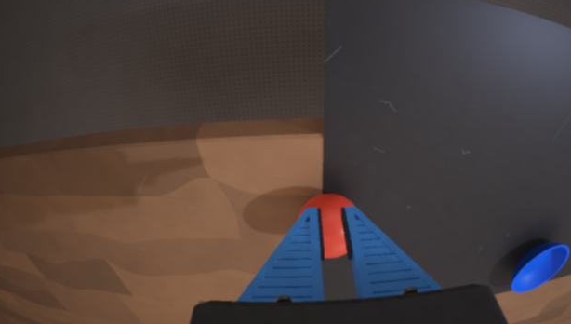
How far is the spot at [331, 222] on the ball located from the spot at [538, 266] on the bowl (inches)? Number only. 11.5
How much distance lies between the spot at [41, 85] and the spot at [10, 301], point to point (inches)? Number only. 37.6
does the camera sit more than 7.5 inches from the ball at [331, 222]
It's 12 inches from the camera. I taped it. Yes
